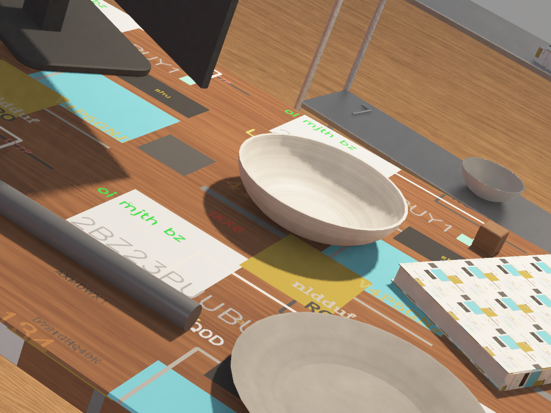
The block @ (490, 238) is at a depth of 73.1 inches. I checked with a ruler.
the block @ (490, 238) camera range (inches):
73.1
